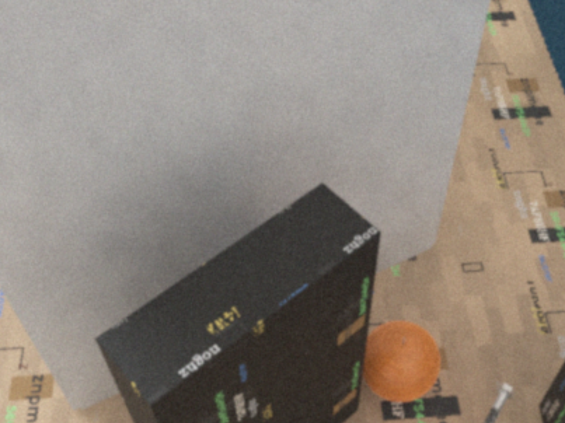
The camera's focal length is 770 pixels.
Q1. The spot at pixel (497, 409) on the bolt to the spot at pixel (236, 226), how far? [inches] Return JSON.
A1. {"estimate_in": 12.4}

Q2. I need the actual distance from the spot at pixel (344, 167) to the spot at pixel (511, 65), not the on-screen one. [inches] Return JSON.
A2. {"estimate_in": 19.4}

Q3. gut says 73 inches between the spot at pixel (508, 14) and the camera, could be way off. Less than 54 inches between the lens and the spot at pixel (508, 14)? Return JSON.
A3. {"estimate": true}

